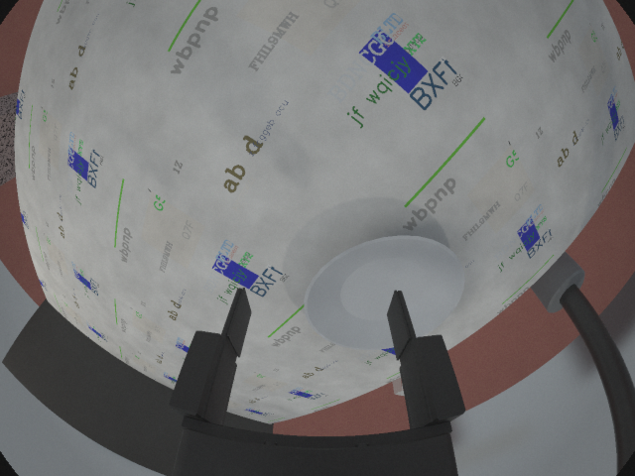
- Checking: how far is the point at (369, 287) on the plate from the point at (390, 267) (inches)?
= 1.1
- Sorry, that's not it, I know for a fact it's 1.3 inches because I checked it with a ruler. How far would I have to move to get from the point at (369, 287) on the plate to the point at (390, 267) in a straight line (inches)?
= 1.3
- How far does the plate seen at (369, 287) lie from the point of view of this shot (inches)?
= 9.8
